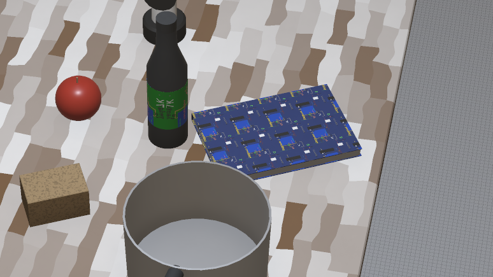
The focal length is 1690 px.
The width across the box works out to 0.09 m.
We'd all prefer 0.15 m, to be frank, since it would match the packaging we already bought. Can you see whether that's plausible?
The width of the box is 0.09 m.
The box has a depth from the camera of 2.39 m.
